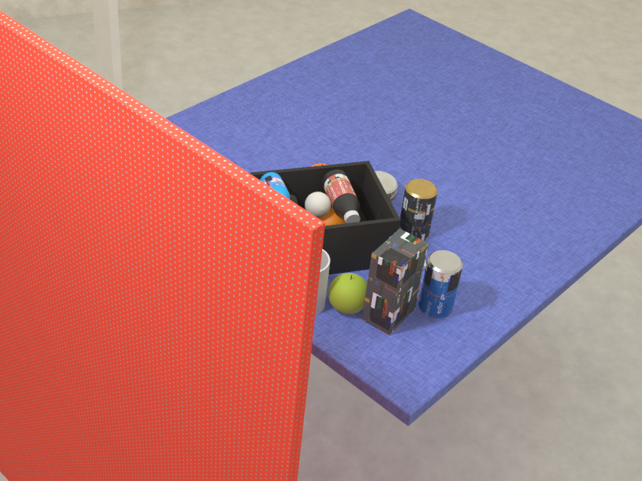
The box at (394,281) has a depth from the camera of 1.7 m.
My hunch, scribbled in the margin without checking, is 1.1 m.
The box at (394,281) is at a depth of 1.7 m.
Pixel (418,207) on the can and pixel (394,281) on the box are 0.3 m apart.
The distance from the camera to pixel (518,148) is 2.3 m.
